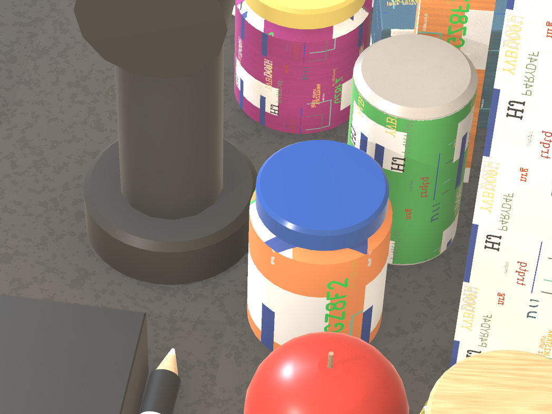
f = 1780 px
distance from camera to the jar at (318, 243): 35 inches.
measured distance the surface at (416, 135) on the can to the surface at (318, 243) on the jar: 3.4 inches.
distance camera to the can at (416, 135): 36.7 inches.
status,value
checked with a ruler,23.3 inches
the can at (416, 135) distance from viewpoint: 23.3 inches.
